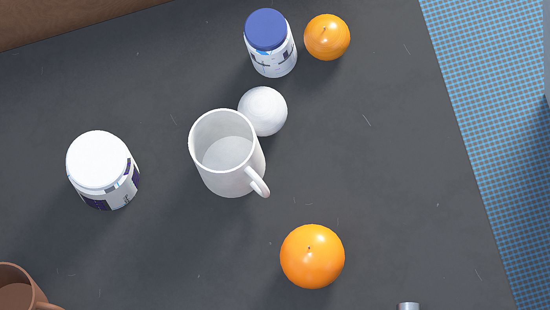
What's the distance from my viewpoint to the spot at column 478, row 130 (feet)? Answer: 13.3 feet
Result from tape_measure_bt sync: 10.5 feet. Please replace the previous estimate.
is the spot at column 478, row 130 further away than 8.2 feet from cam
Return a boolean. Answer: True
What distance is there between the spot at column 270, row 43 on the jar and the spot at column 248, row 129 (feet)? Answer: 0.3 feet
